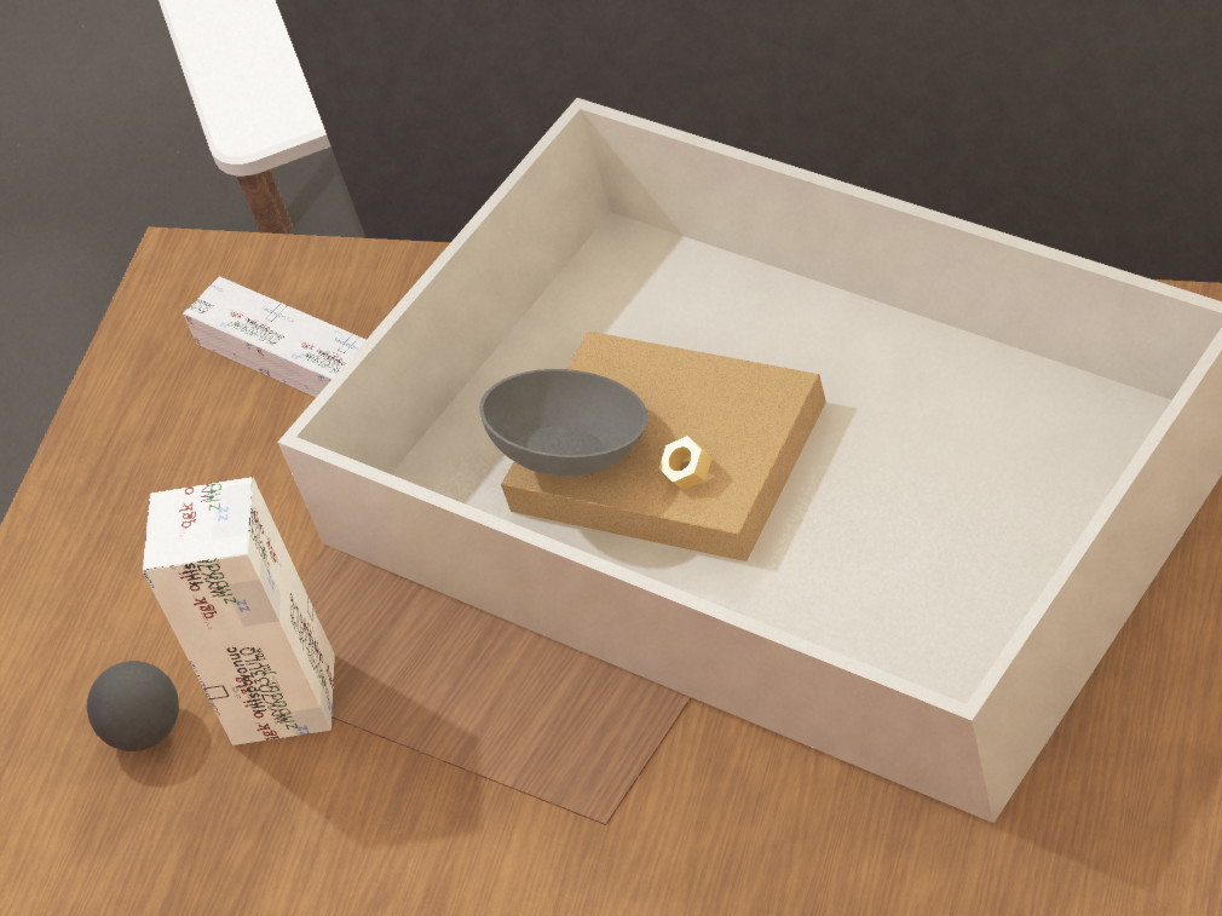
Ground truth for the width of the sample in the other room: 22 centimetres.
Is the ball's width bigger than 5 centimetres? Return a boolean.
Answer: True
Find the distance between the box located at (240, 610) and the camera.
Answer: Approx. 219 centimetres.
